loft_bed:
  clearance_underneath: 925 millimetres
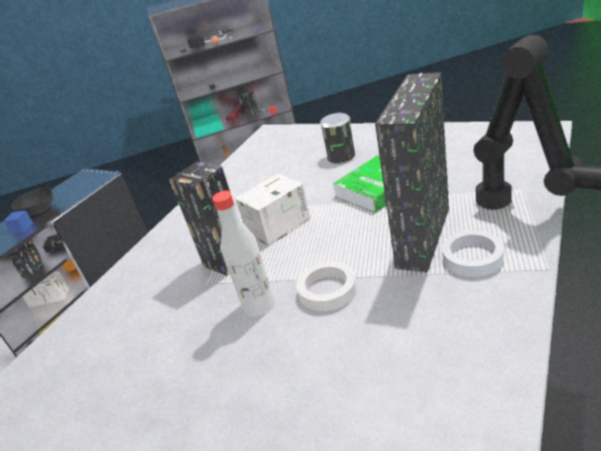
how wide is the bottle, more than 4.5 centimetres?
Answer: Yes
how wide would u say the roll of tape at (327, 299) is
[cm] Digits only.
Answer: 10.3
